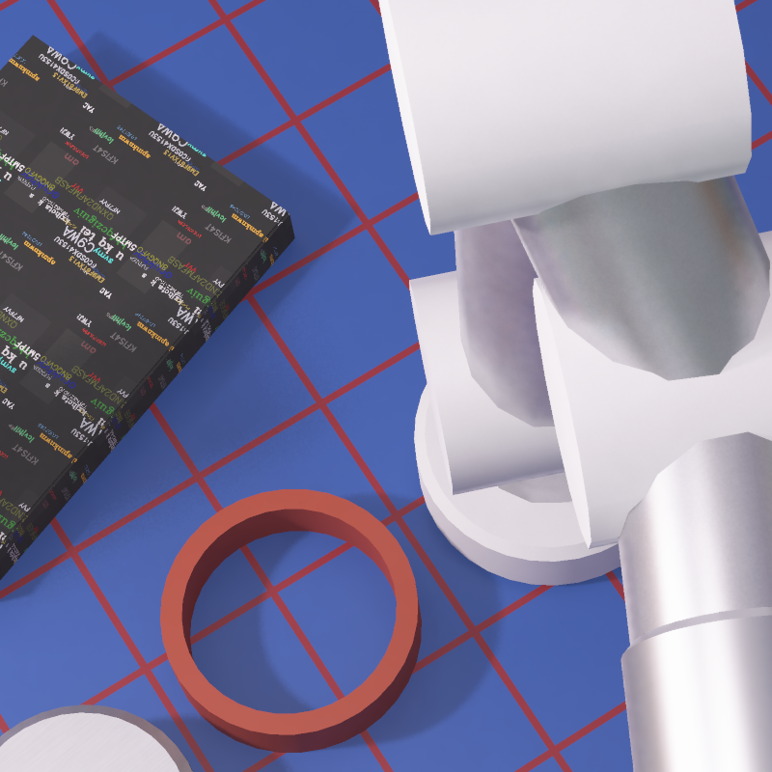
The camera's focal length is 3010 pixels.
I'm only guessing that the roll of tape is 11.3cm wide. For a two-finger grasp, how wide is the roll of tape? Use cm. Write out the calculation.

Depth: about 106.4 cm
Opposite edges: (169, 661), (414, 580)
Apparent span = sqrt((414 - 169)^2 + (661 - 580)^2) = 258 px
Physical span = depth * apparent span / focal length = 106.4 * 258 / 3010 = 9.1 cm
